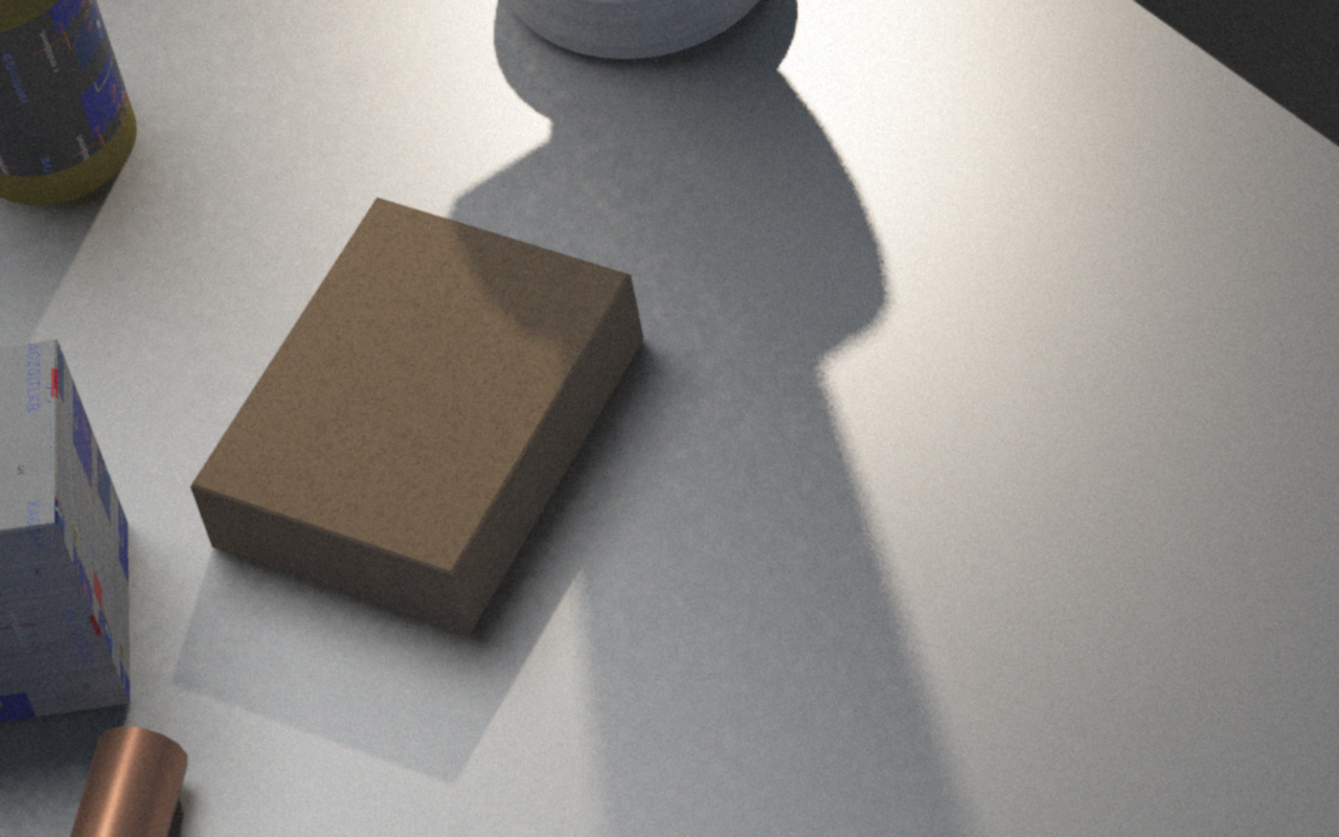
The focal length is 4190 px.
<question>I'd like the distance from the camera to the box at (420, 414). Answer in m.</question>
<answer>About 1.26 m.</answer>
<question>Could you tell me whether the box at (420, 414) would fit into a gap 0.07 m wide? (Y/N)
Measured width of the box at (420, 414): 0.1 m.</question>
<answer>N.</answer>
